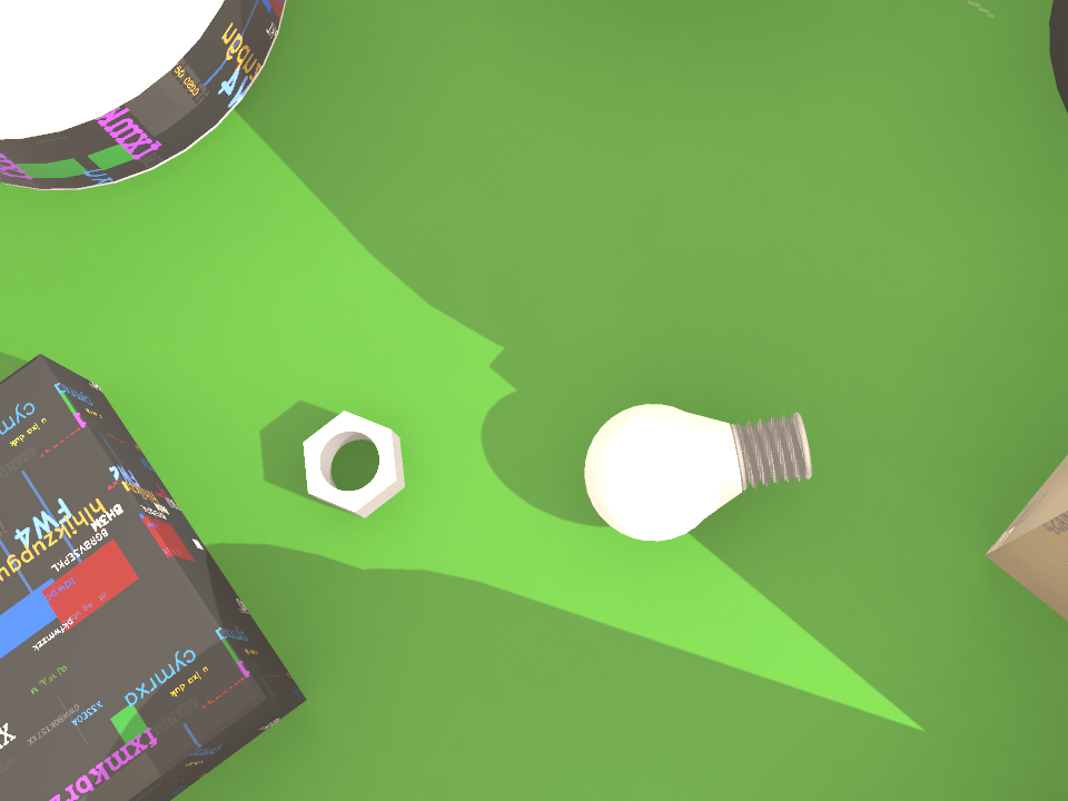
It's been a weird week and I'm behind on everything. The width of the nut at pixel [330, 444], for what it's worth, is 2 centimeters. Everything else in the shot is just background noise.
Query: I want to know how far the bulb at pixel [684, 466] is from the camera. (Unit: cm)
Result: 25.4 centimetres
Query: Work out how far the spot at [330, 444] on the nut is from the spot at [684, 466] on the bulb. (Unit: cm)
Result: 6.8 centimetres
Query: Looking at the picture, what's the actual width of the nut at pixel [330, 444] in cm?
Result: 2 centimetres
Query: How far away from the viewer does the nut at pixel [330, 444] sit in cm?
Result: 27.9 centimetres
